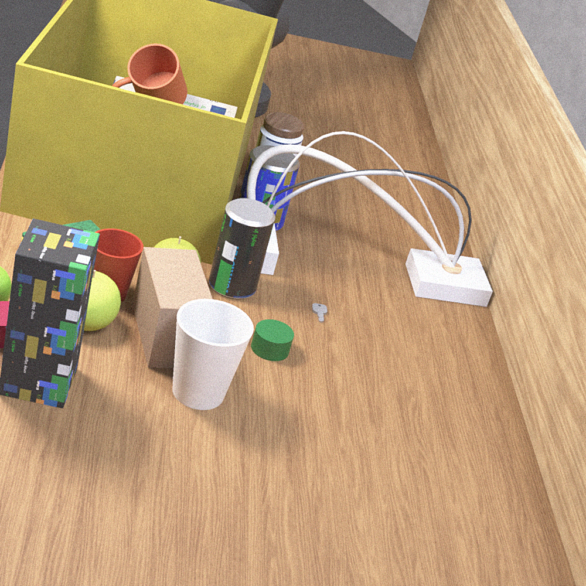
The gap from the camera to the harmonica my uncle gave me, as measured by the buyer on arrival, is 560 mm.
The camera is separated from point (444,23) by 2213 mm.
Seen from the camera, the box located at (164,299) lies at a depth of 1338 mm.
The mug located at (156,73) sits 1799 mm from the camera.
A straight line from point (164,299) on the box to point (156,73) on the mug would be 583 mm long.
